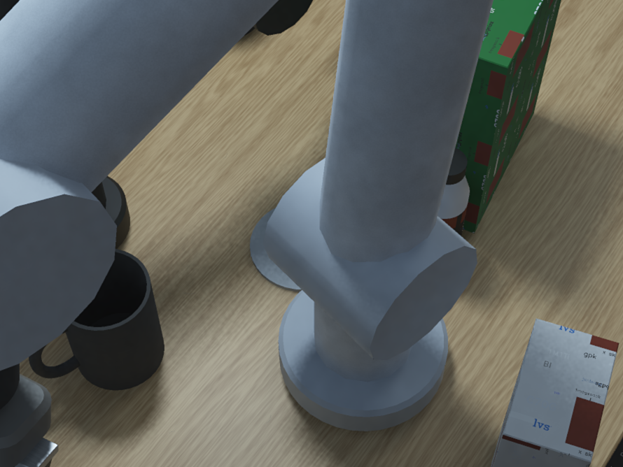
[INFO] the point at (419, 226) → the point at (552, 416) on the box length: 16 centimetres
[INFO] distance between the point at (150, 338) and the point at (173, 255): 13 centimetres
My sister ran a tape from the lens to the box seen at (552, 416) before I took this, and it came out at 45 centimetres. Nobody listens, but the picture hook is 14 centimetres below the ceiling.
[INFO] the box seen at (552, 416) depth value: 45 centimetres
